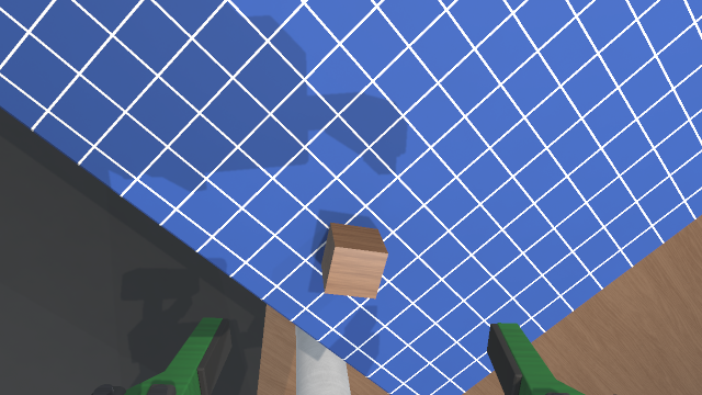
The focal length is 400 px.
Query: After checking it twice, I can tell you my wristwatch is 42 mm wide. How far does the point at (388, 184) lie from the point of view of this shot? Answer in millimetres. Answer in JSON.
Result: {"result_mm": 228}
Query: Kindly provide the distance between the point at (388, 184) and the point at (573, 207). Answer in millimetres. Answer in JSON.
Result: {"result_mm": 119}
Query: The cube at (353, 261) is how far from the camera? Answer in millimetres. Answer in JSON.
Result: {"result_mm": 211}
